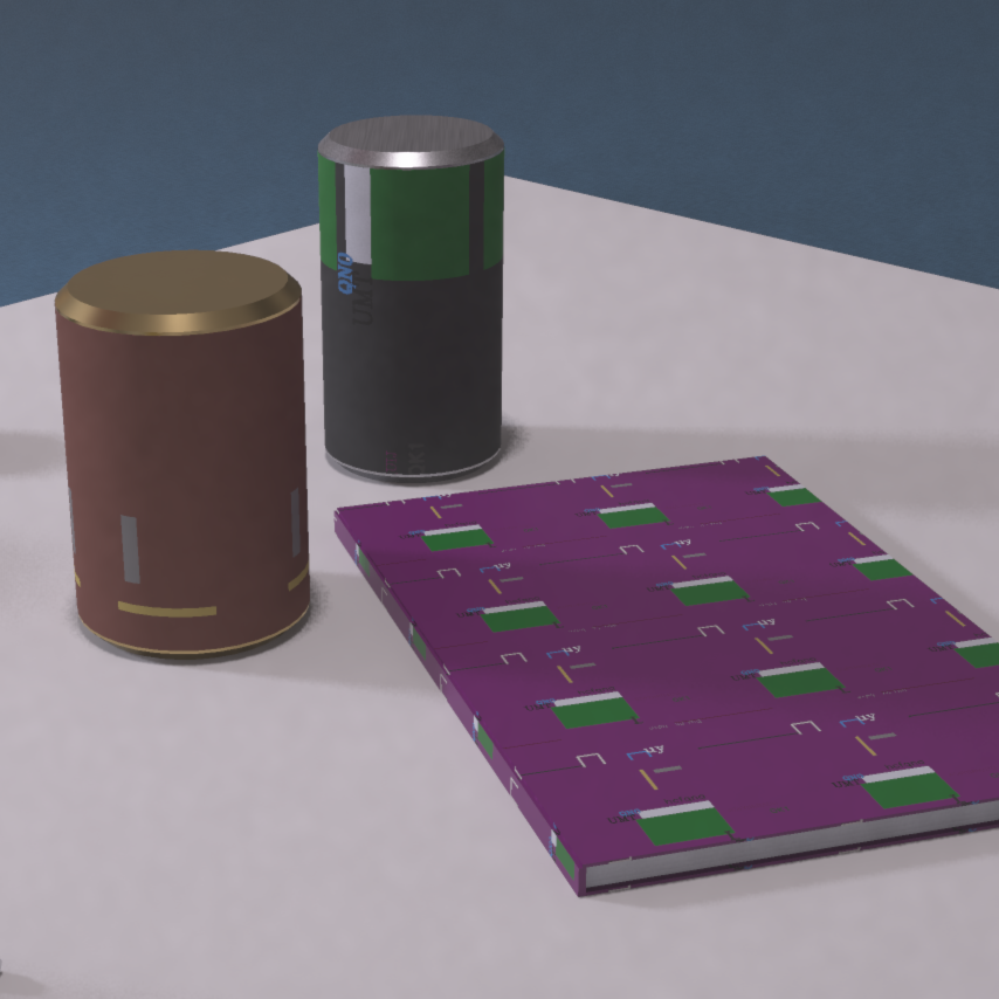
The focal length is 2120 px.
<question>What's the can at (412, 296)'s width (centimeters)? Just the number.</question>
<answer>6.4</answer>
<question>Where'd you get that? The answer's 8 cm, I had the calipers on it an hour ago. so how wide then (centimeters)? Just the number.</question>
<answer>8</answer>
